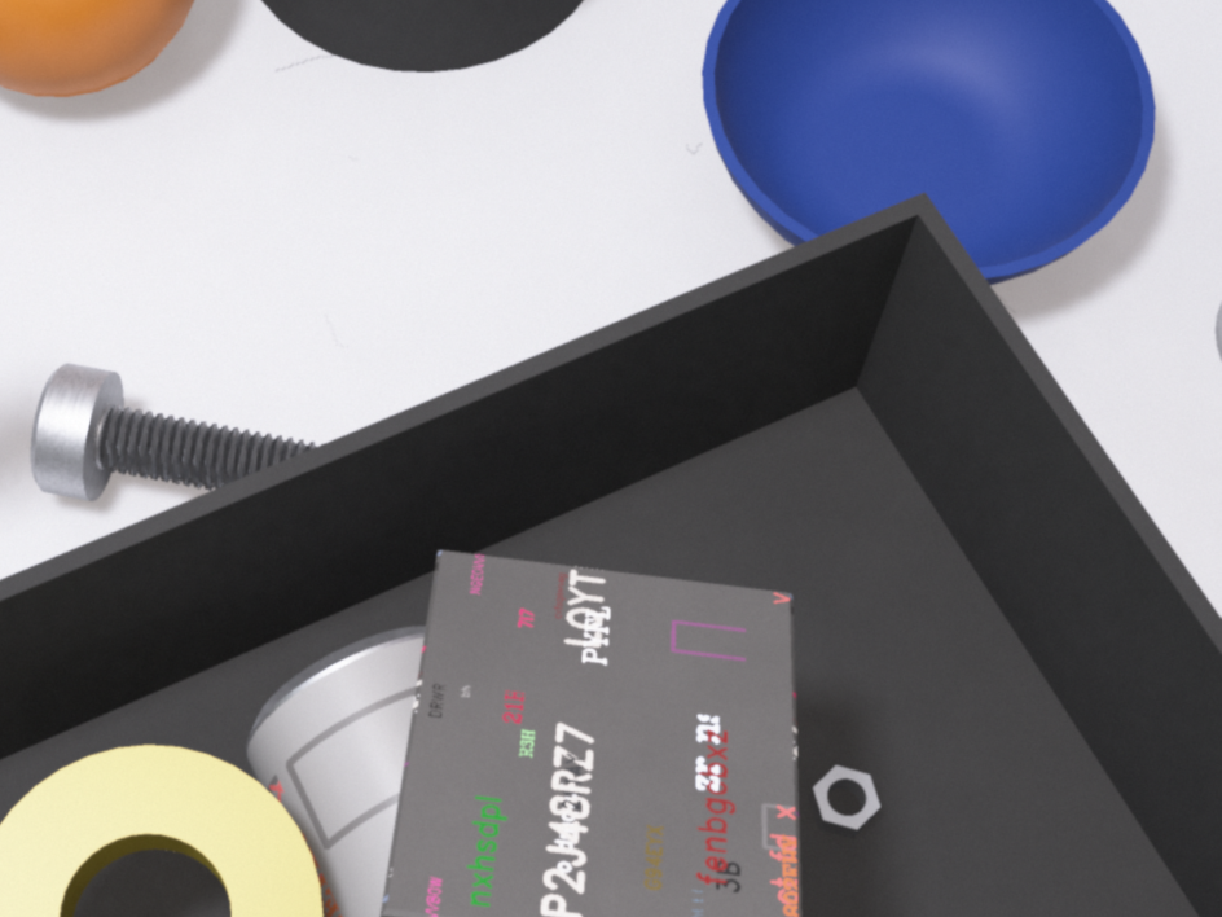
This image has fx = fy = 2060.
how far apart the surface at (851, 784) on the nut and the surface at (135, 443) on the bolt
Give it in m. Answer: About 0.177m, straight-line.
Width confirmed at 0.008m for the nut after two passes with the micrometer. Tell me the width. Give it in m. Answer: 0.008m, as you mentioned.
